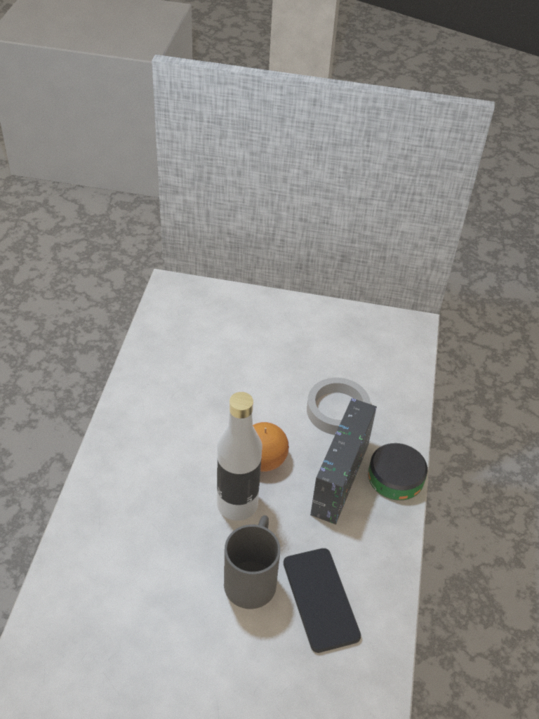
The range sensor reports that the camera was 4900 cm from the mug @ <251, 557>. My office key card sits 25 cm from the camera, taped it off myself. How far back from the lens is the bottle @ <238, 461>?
~114 cm
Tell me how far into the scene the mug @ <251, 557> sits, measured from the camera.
It looks closer to 119 cm, so I'd double-check that 4900 cm.
